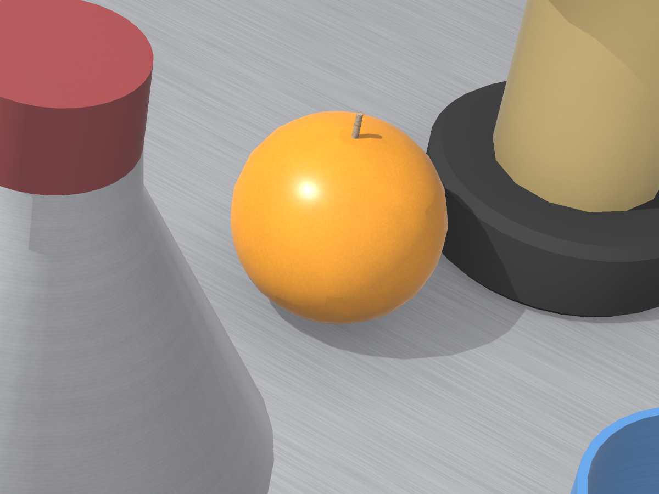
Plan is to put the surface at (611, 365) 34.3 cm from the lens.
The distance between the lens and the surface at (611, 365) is 74.8 cm.
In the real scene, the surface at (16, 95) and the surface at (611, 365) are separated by 48.7 cm, point to point.
